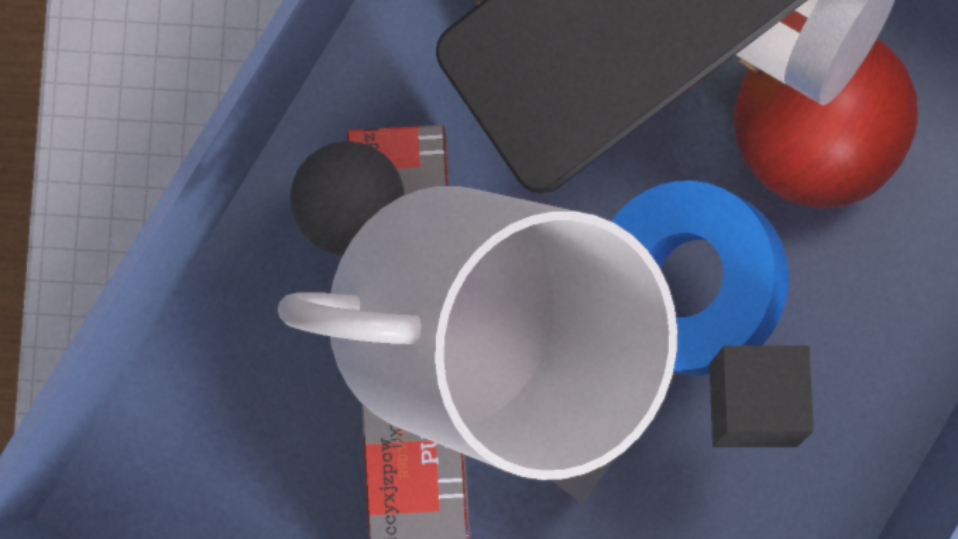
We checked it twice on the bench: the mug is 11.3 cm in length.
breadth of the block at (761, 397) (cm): 3.2
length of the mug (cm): 11.3
